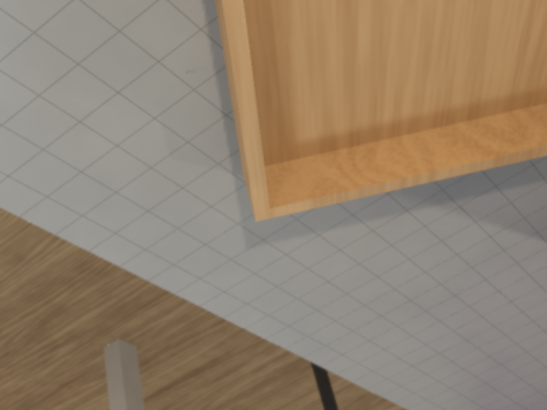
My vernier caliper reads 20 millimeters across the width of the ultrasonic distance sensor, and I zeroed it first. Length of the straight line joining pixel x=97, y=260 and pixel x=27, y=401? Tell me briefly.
Straight-line distance, pixel x=97, y=260 to pixel x=27, y=401: 742 millimeters.
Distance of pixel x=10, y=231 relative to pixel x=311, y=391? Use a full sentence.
The straight-line distance between pixel x=311, y=391 and pixel x=10, y=231 is 1406 millimeters.
